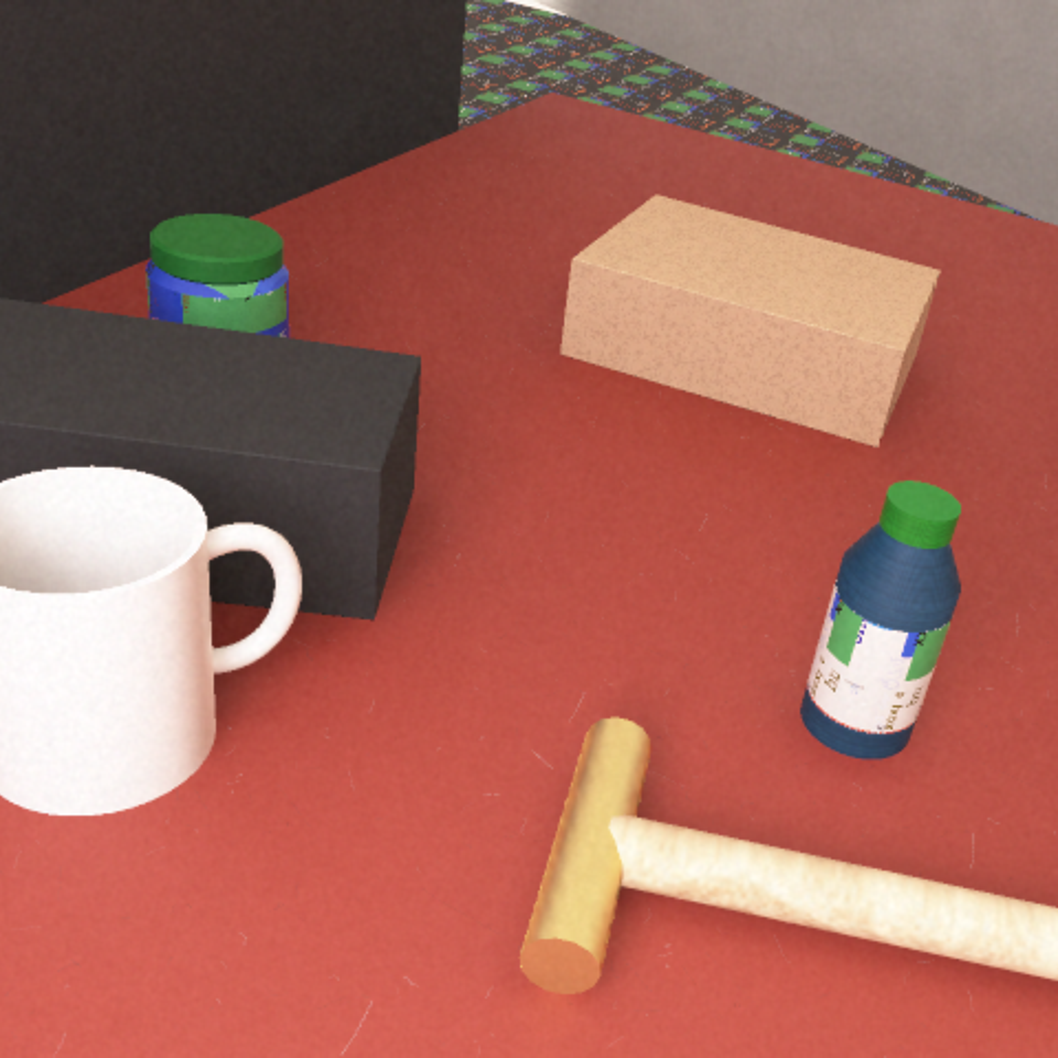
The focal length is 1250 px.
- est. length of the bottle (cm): 12.1
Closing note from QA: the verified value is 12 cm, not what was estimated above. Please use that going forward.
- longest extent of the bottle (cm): 12
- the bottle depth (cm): 49.6
